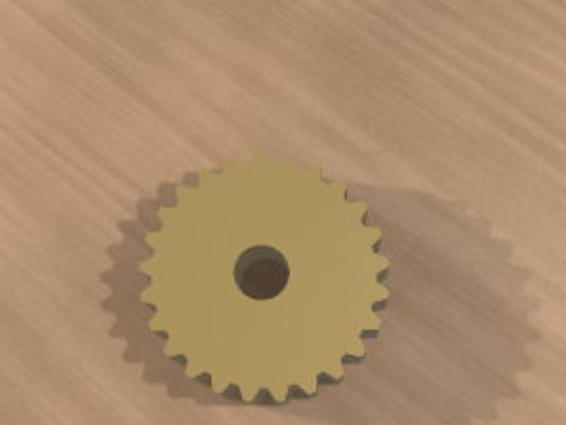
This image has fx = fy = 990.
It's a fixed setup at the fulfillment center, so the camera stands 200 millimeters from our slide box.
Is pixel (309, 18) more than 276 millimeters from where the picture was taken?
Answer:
no
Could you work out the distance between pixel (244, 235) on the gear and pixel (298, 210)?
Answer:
About 12 millimeters.
